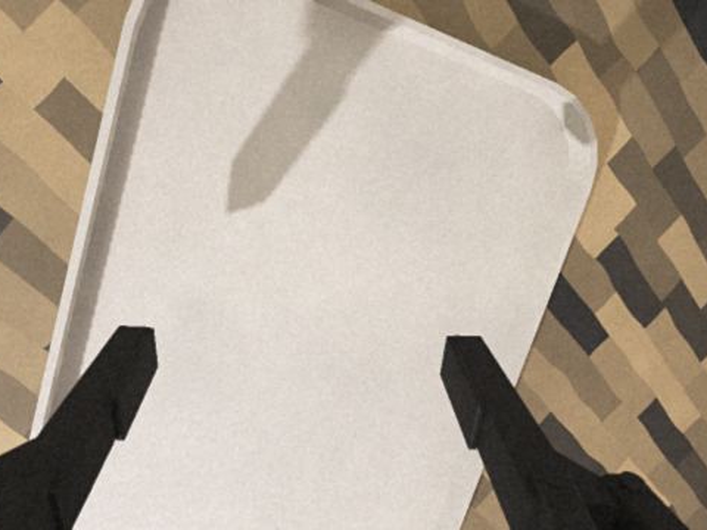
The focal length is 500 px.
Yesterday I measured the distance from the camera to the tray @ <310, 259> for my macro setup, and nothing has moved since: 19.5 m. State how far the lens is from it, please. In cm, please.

It looks closer to 19.5 cm, so I'd double-check that 19.5 m.

